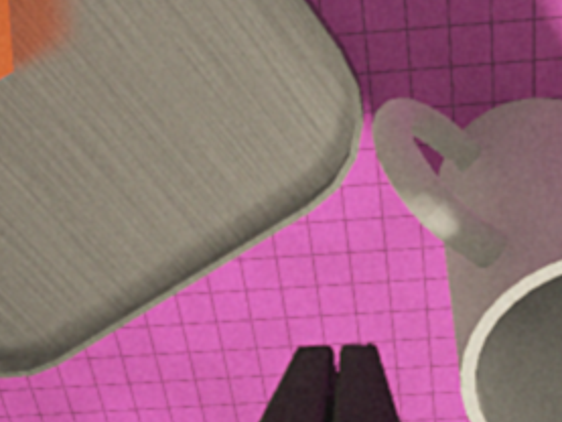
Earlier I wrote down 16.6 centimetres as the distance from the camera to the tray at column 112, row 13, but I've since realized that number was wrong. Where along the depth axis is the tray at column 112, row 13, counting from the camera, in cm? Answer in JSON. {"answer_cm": 23}
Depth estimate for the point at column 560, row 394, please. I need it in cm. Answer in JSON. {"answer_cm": 19.3}
